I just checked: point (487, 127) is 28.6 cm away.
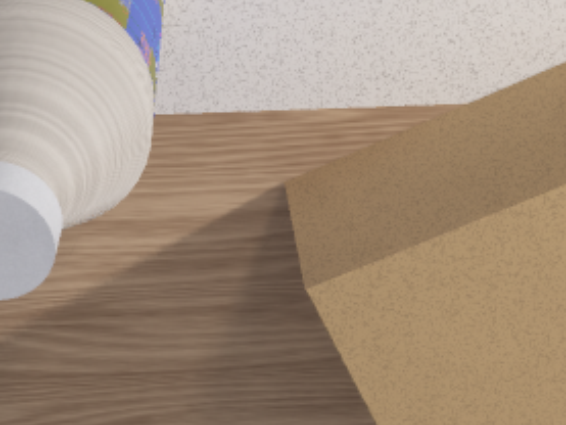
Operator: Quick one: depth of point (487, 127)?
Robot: 28.6 cm.
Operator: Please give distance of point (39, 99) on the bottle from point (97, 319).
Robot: 19 cm.
